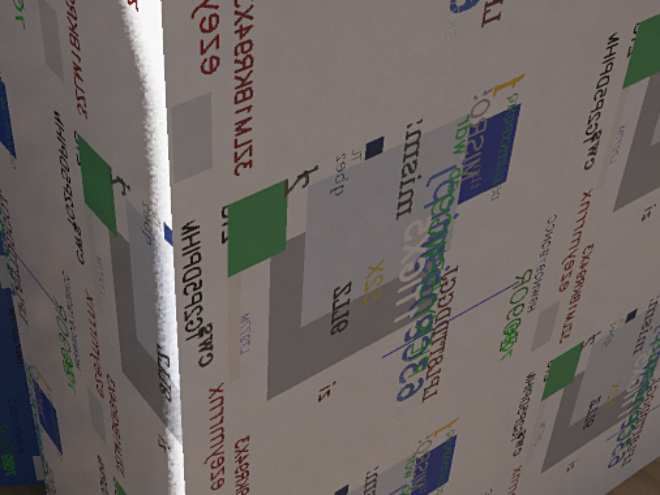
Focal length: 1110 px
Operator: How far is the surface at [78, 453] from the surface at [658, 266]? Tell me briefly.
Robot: 12 centimetres or so.
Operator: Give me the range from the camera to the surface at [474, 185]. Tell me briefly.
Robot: Depth: 17 centimetres.
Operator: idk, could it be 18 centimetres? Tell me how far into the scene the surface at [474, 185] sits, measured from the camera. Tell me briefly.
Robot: About 17 centimetres.
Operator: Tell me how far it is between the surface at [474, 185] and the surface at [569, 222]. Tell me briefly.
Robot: They're about 3 centimetres apart.
